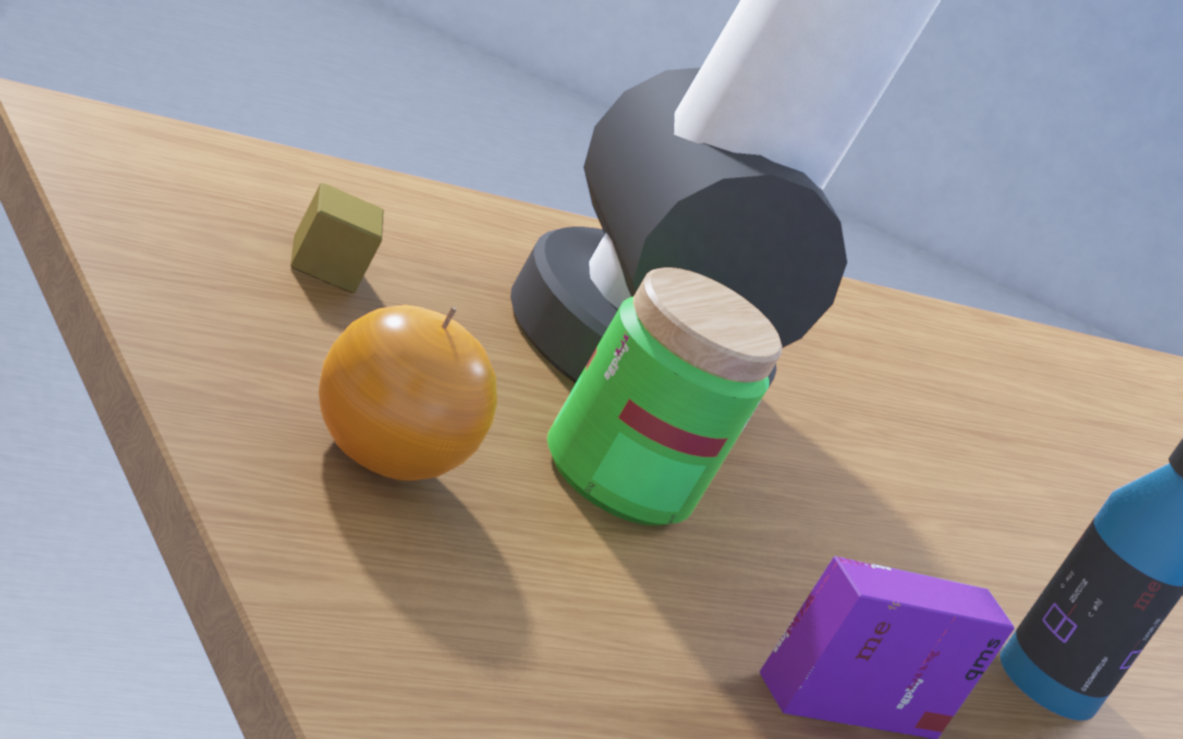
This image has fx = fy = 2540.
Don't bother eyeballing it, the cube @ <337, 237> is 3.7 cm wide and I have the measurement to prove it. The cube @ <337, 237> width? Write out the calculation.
True span = 3.7 cm, as given
No estimate is needed, so the answer is 3.7 cm.
